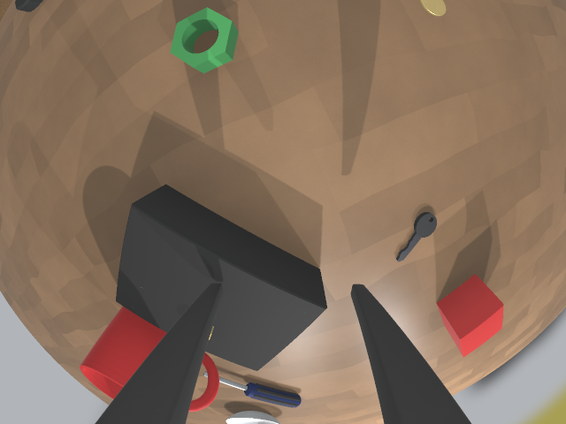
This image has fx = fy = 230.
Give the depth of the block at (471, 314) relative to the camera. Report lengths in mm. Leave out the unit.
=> 134
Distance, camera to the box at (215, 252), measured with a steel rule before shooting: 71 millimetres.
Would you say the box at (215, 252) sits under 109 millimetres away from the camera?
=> yep
